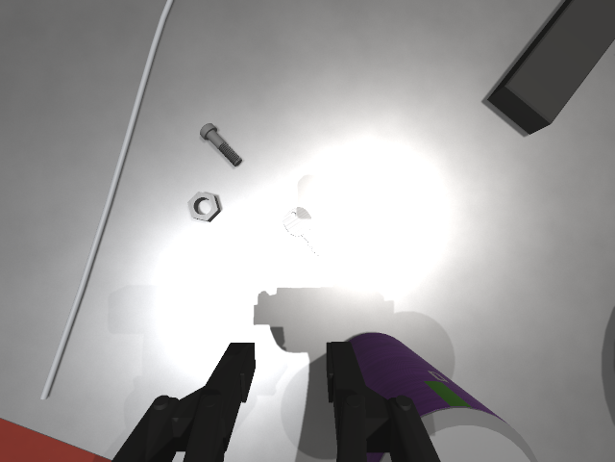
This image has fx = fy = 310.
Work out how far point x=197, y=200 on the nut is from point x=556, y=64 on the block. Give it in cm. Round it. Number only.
29
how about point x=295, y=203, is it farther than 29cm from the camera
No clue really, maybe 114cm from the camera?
No.
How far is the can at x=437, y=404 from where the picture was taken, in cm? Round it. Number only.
12
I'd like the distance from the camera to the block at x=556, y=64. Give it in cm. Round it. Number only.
23
